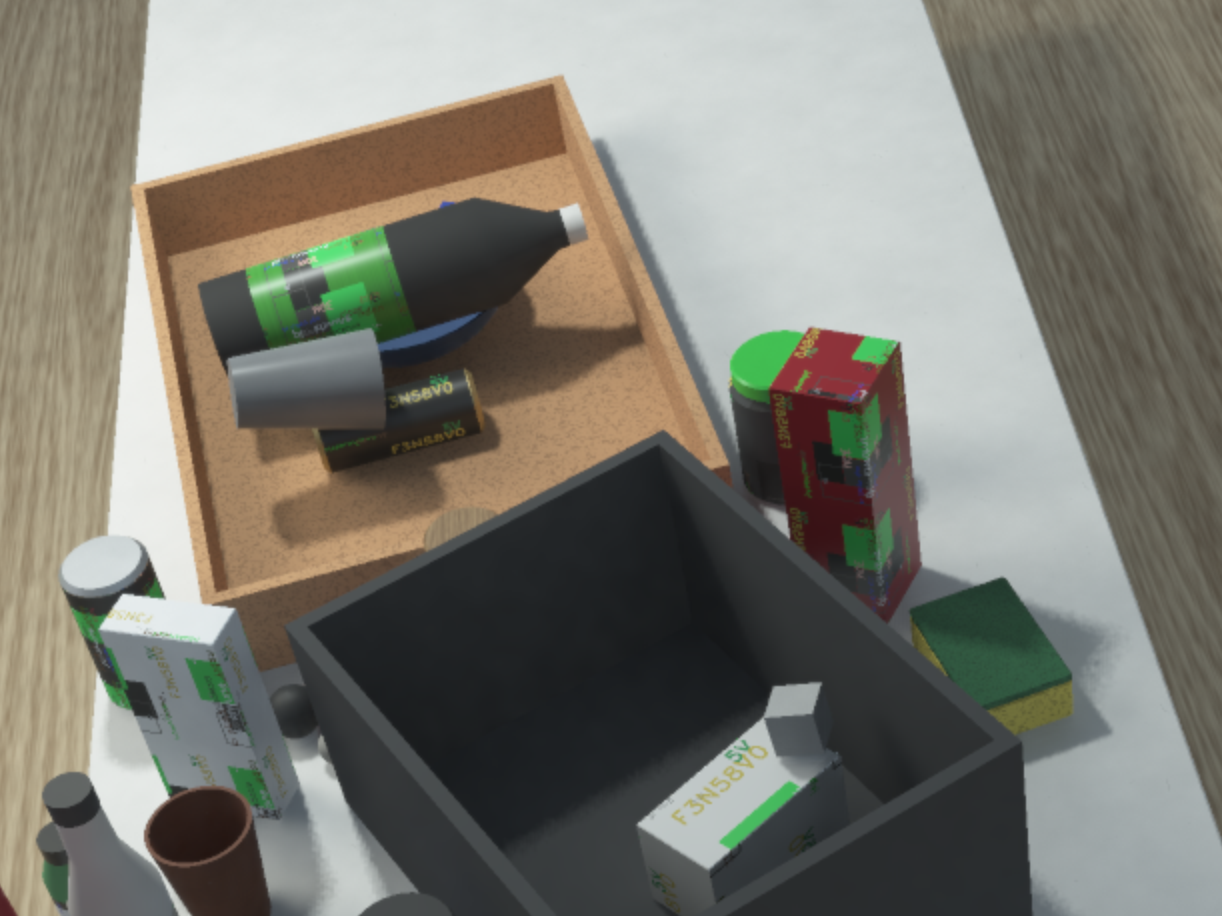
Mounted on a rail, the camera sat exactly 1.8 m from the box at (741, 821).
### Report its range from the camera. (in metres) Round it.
1.8 m

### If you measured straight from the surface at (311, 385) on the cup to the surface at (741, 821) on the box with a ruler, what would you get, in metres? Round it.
0.6 m

